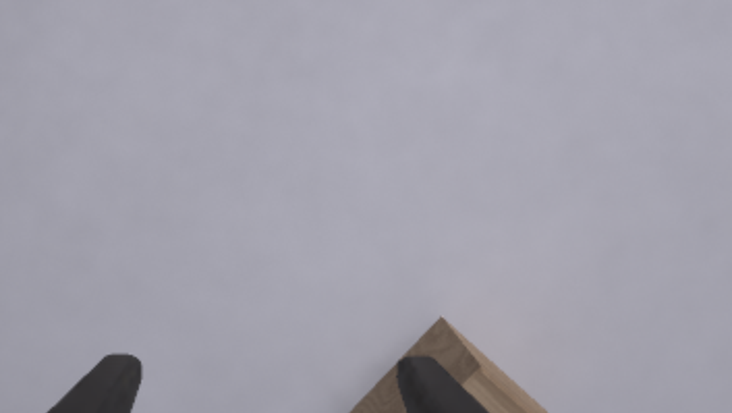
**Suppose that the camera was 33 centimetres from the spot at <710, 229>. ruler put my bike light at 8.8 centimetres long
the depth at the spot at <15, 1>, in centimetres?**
28 centimetres

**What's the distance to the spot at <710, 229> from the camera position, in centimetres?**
33 centimetres

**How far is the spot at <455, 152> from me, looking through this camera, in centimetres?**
31.1 centimetres

